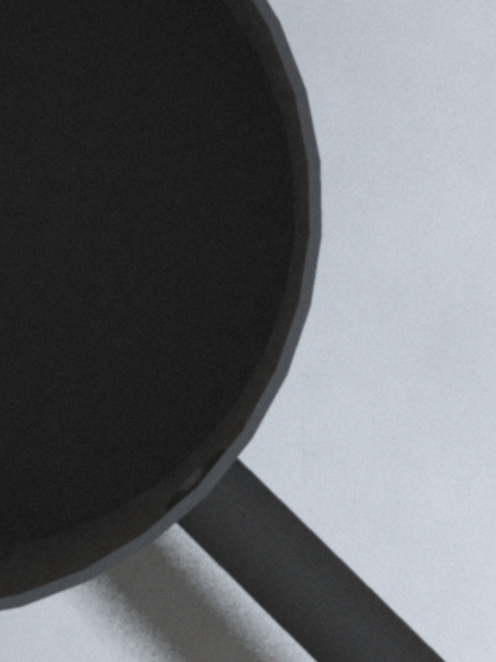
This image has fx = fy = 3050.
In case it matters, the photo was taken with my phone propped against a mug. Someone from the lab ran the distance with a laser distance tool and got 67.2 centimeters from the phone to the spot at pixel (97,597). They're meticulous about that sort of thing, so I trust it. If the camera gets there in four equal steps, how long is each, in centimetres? 16.8 centimeters
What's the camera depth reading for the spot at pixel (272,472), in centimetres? 67.1 centimeters
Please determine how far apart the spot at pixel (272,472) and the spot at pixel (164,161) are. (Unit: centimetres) 7.2 centimeters
